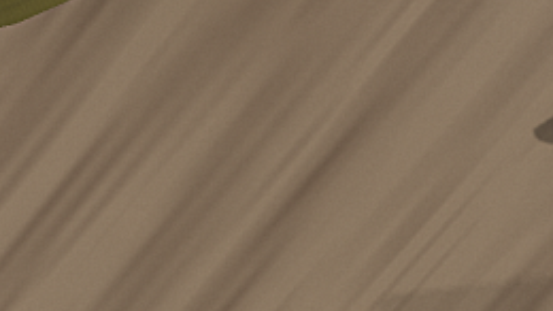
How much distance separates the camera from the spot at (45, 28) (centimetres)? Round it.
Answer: 15 cm
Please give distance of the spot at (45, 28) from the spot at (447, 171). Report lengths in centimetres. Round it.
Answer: 7 cm
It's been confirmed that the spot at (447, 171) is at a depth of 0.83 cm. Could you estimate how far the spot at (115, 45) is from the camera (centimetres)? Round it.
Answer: 15 cm
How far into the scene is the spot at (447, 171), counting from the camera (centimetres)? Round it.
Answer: About 16 cm, going by the photo. Is 0.83 cm a typo?
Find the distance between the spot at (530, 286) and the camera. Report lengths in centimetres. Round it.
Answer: 17 cm
